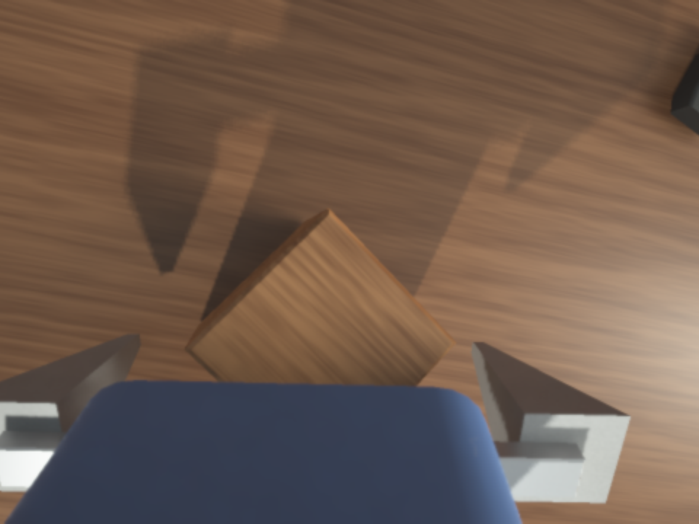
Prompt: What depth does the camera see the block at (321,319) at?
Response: 140 millimeters from the camera.

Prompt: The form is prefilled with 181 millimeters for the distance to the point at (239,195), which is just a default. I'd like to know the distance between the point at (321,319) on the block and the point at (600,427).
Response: Around 70 millimeters, point to point.

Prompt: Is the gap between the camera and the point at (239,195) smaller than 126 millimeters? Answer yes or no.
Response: no

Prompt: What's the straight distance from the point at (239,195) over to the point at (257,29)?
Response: Around 58 millimeters, point to point.

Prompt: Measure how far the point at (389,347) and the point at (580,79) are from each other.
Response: Around 142 millimeters, point to point.

